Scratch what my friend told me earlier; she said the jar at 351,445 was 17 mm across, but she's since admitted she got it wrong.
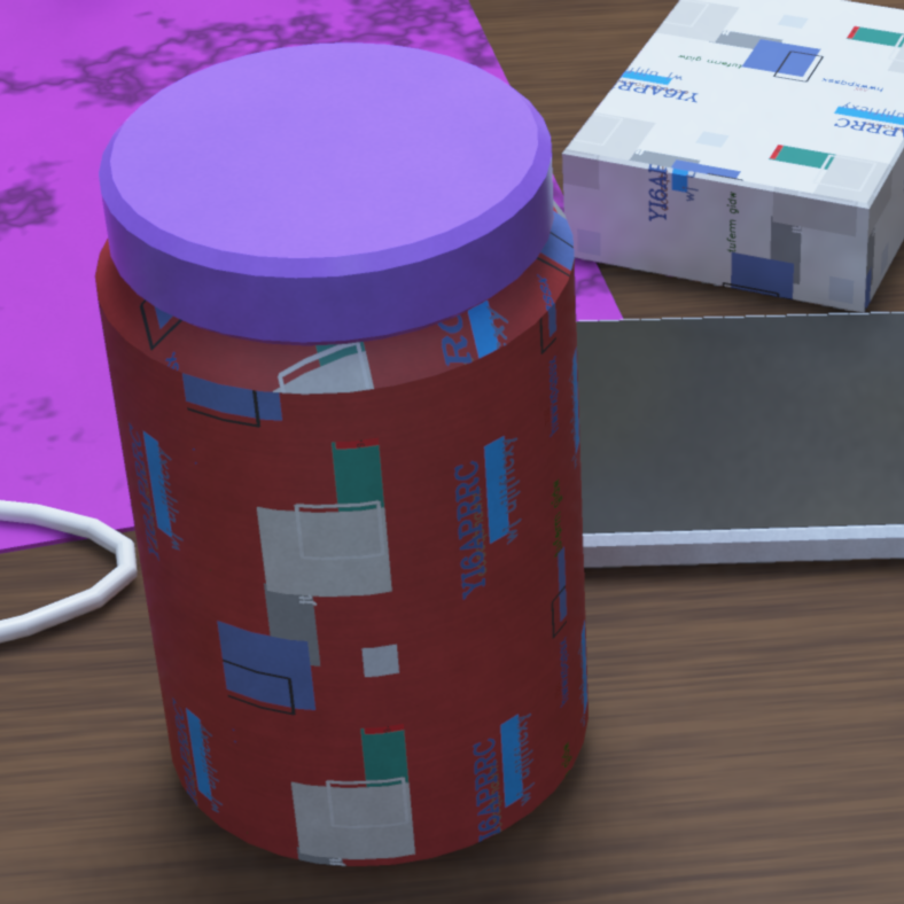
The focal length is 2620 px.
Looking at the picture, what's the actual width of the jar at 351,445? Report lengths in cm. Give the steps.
Depth ≈ 41.4 cm
Edges: (123, 462), (580, 446)
Size in pixels = √((580 − 123)² + (462 − 446)²) = 457 px
Physical size = depth × size in pixels ÷ focal length = 41.4 × 457 ÷ 2620 = 7.2 cm
